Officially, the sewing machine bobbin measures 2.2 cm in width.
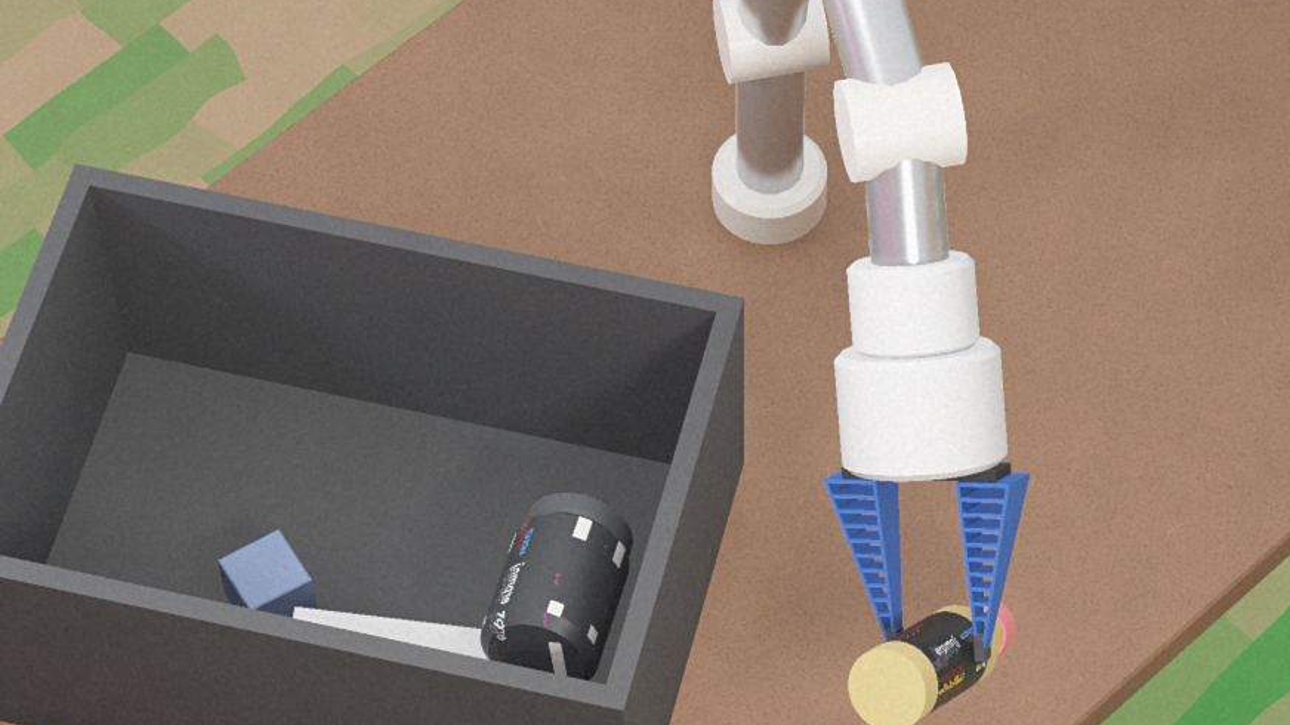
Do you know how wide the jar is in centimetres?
6 cm, roughly.

